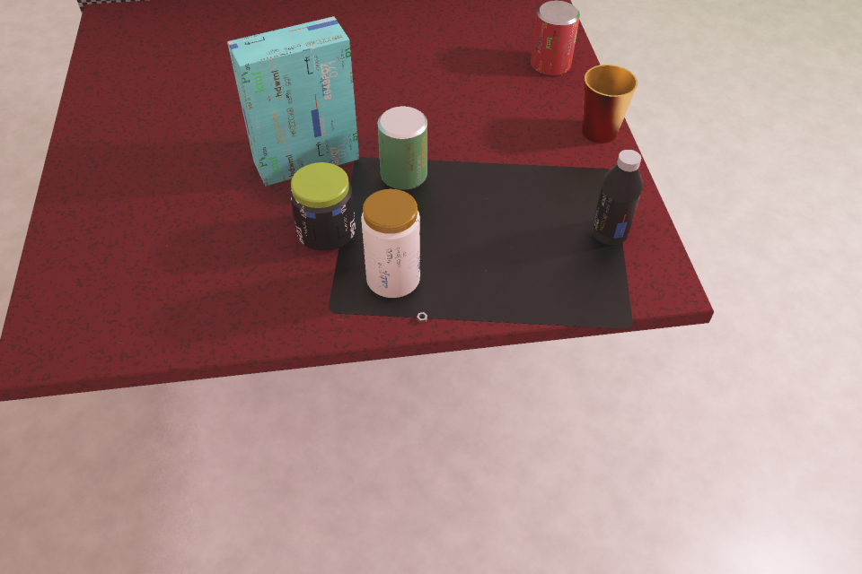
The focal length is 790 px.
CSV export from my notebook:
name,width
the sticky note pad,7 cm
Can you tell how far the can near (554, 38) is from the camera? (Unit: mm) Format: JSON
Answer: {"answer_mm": 1353}
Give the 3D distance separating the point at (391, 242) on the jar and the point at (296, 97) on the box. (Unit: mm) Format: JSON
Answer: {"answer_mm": 294}
